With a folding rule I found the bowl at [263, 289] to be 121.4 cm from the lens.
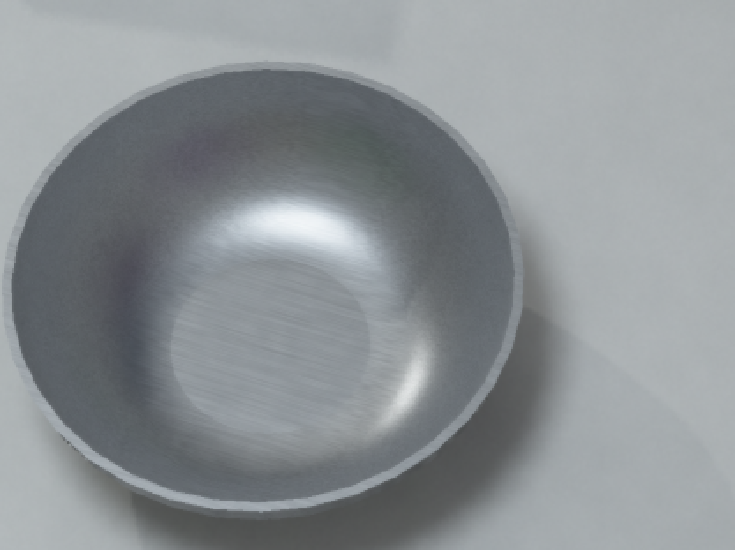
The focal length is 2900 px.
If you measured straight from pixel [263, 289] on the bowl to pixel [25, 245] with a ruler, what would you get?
Straight line: 10.6 cm.
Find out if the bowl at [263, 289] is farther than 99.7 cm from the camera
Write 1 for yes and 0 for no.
1
